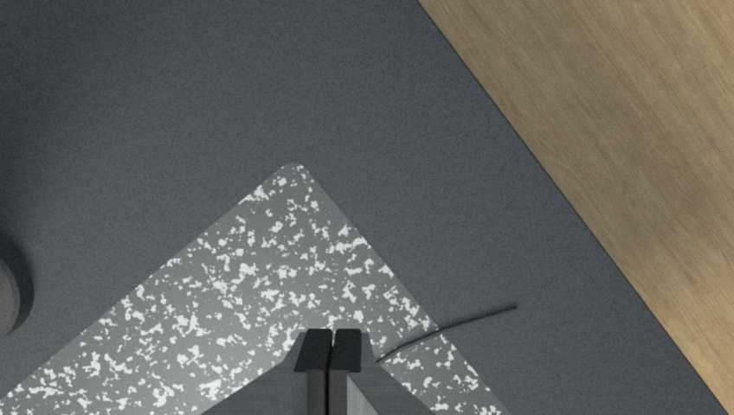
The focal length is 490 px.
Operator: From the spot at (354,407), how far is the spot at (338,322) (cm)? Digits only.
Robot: 28.6
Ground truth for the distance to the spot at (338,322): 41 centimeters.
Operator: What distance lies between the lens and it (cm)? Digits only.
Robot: 41
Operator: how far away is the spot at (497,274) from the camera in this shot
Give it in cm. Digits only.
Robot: 40.8
